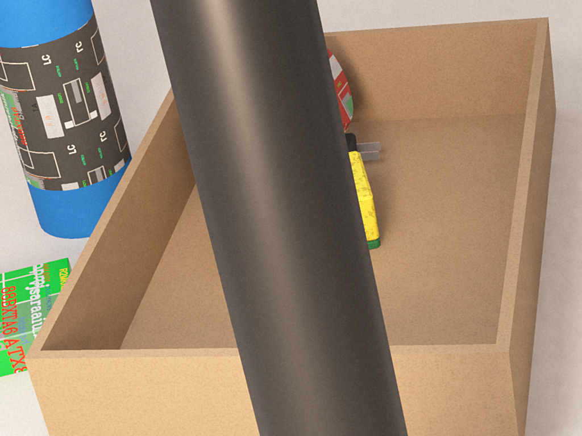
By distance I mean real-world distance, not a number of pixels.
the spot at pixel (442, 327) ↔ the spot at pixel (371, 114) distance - 27 centimetres
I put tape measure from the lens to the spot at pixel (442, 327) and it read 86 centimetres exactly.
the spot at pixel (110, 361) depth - 77 centimetres
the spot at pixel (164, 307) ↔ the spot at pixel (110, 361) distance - 16 centimetres
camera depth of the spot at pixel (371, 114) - 108 centimetres
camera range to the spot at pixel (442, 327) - 86 centimetres
